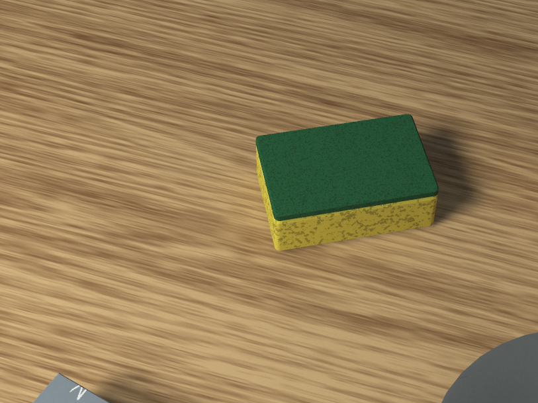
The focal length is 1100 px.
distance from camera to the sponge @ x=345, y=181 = 654 mm.
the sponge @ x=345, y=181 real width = 72 mm.
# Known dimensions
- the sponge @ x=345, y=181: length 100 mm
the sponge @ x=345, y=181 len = 100 mm.
